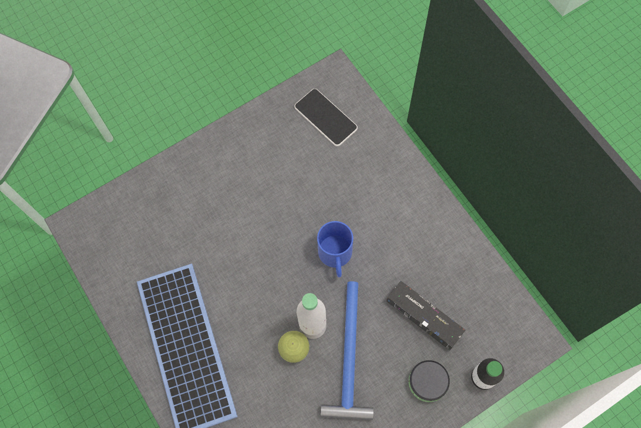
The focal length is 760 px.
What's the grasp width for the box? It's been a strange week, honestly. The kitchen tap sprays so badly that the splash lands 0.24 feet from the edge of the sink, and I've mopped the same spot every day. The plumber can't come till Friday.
roughly 0.2 feet

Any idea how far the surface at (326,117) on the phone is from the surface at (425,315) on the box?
roughly 1.8 feet

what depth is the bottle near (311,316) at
roughly 5 feet

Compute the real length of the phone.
roughly 0.5 feet

